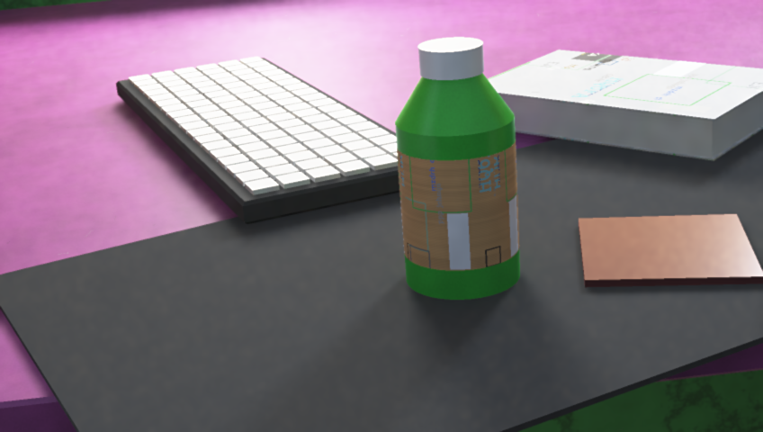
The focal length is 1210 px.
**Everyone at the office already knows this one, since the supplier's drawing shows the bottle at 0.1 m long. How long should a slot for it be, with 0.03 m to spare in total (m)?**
It works out to 0.13 m.

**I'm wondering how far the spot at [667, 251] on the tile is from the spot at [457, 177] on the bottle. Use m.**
0.099 m

